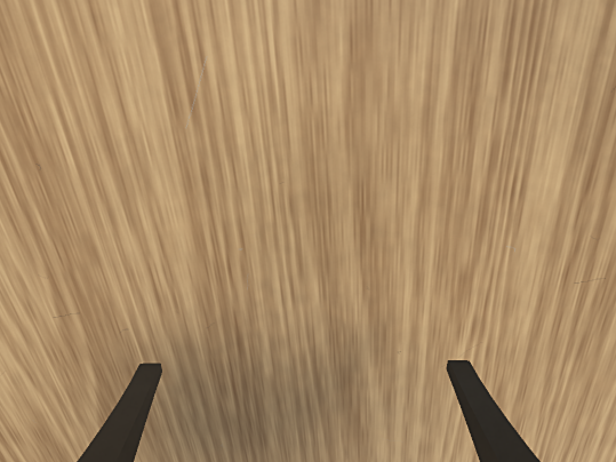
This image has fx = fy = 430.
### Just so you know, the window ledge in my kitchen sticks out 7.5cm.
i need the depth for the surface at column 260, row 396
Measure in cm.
19.3

